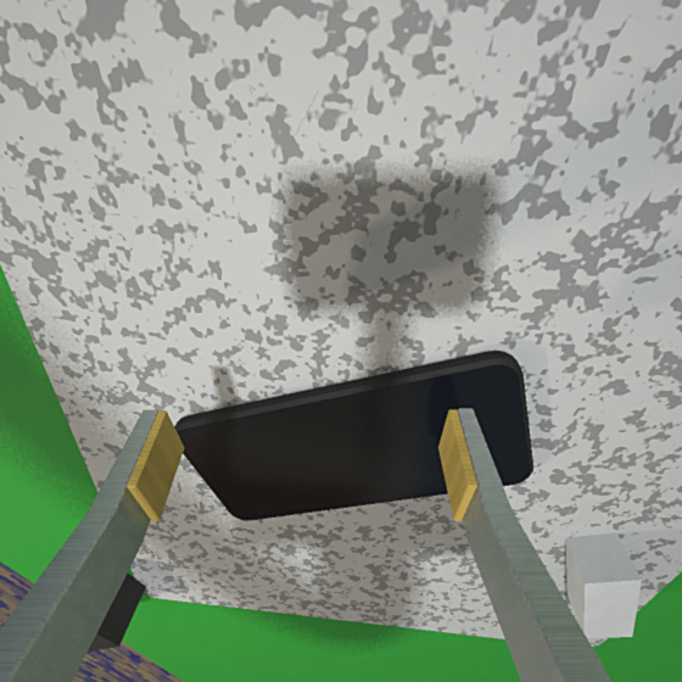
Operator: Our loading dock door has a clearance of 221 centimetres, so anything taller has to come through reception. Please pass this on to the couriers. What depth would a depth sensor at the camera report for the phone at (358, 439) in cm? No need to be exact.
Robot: 17
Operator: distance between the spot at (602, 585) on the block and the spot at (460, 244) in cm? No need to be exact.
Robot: 19
